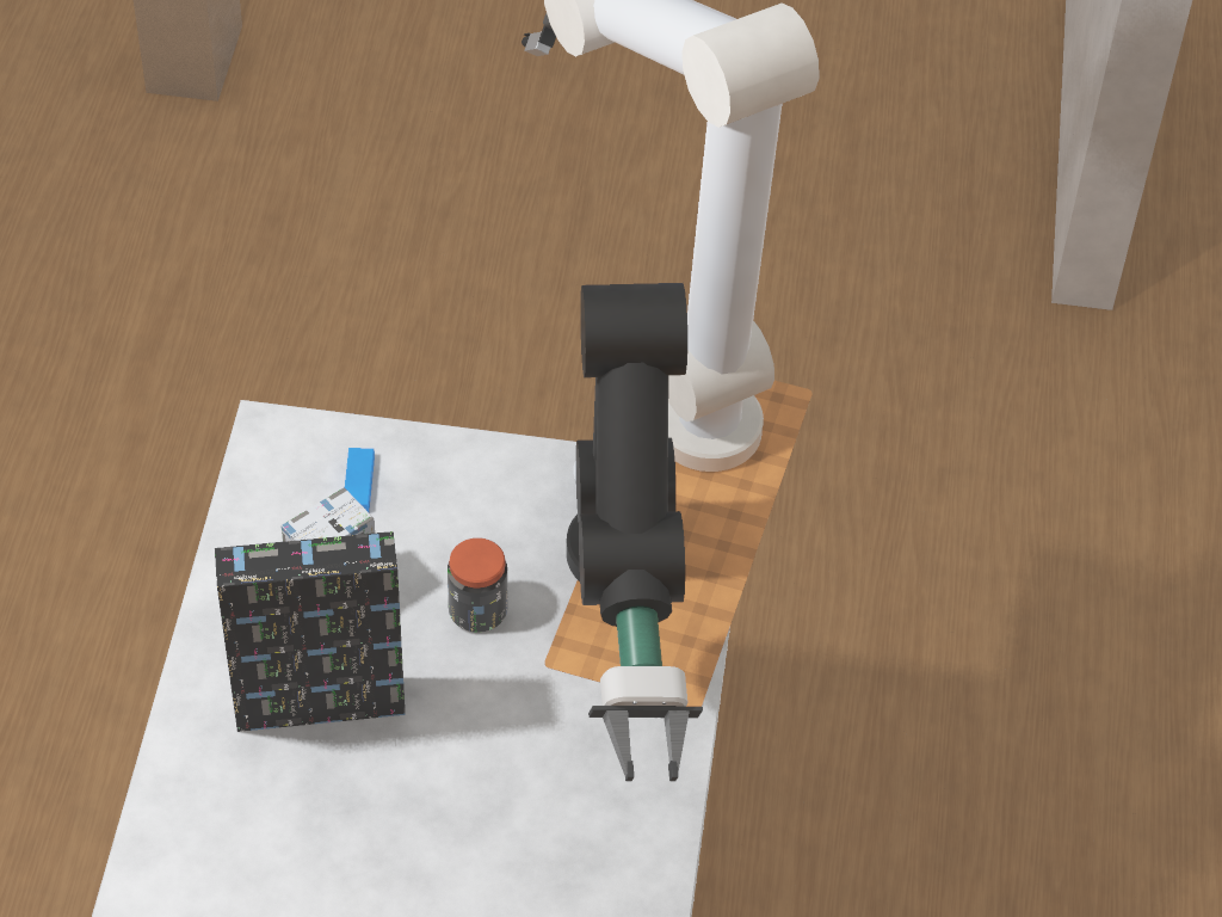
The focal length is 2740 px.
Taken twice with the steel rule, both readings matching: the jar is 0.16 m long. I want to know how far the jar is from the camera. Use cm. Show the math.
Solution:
Actual size = 16.0 cm (from the question)
Endpoints: (477, 537), (477, 631)
Apparent size = 631 - 537 = 94 px
Distance from the camera = focal length × actual size / apparent size = 2740 × 16.0 / 94 = 466.4 cm
